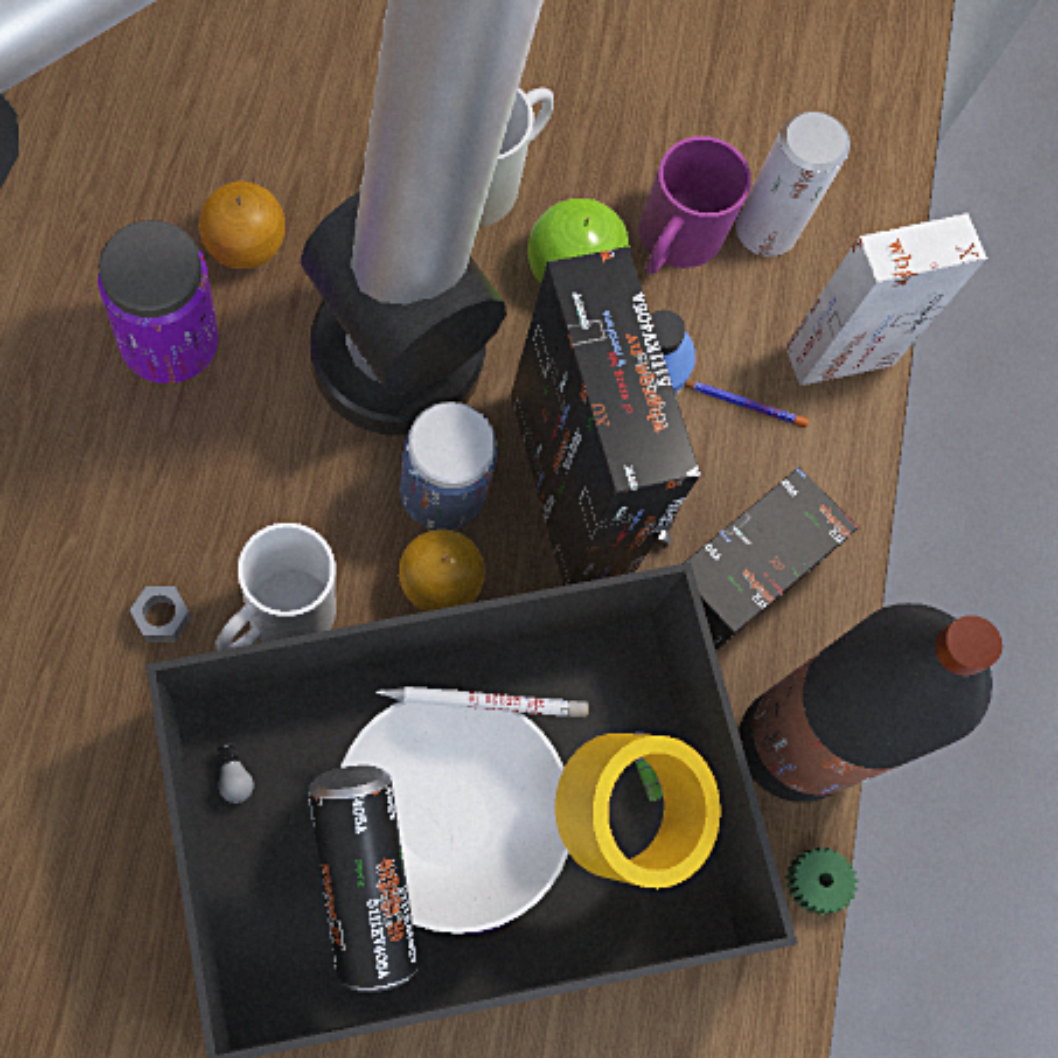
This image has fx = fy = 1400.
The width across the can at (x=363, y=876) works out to 2.1in.
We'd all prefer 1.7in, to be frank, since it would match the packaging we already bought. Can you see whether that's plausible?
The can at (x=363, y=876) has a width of 2.1in.
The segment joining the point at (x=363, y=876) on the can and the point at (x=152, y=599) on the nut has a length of 12.1in.
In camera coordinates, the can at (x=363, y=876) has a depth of 34.1in.
